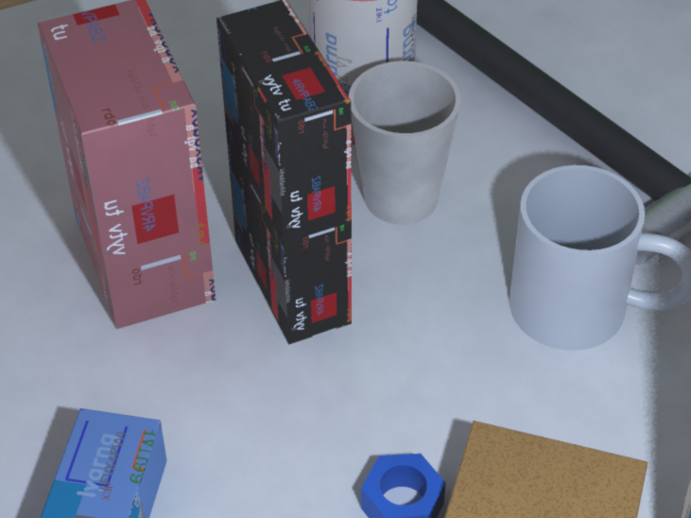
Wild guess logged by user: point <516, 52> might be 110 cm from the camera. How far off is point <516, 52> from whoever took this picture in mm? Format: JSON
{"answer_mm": 1029}
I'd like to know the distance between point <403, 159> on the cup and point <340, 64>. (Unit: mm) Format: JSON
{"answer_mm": 90}
